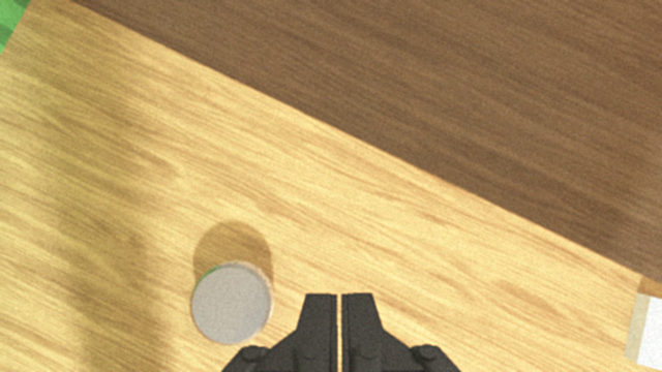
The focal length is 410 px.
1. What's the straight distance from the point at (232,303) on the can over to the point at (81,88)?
11.9 in.
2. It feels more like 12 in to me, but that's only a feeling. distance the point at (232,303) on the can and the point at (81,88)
11.9 in.
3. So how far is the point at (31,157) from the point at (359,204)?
14.8 in.
